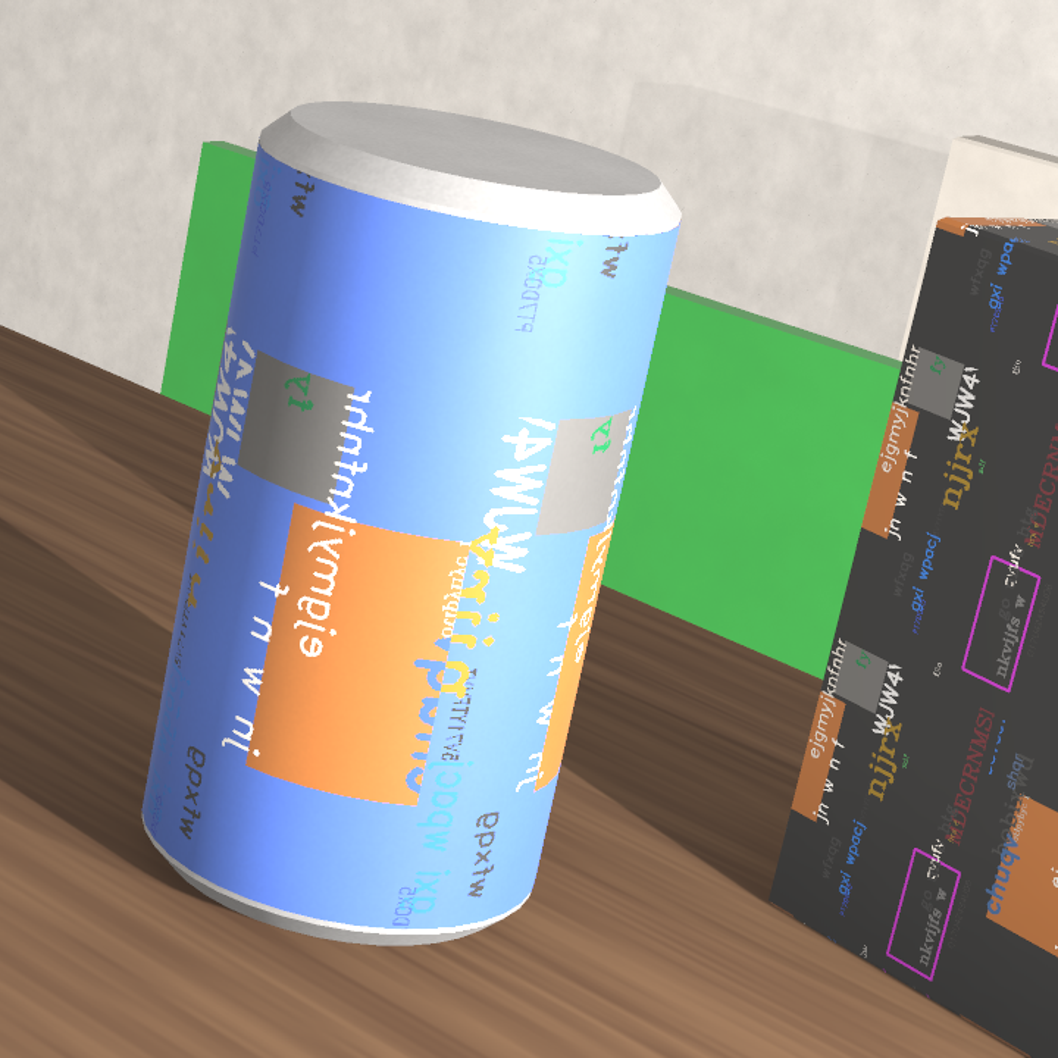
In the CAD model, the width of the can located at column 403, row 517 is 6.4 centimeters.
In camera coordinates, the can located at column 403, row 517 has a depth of 41.9 centimeters.
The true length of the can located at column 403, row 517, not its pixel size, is 13.1 centimeters.
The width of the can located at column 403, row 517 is 6.4 centimeters.
